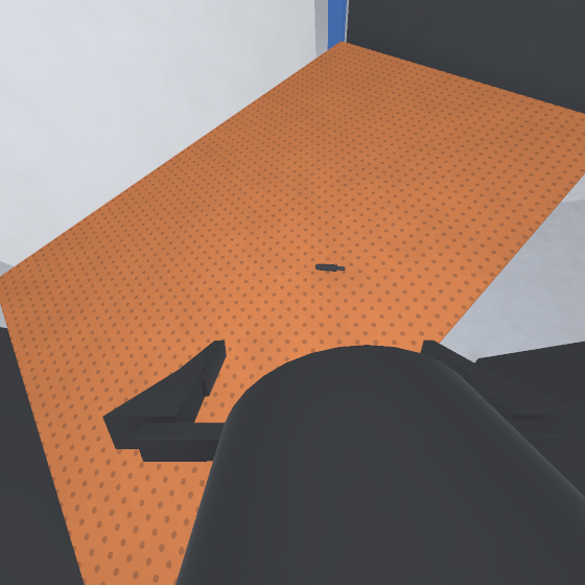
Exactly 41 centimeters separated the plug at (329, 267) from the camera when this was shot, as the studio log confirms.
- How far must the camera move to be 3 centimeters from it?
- Going by the figure you gave, it's 38 centimeters.
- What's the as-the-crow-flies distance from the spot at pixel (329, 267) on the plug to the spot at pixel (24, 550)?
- The 3D distance between the spot at pixel (329, 267) on the plug and the spot at pixel (24, 550) comes to 70.3 centimeters.
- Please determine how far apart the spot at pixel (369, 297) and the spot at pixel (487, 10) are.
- The spot at pixel (369, 297) and the spot at pixel (487, 10) are 74.7 centimeters apart.
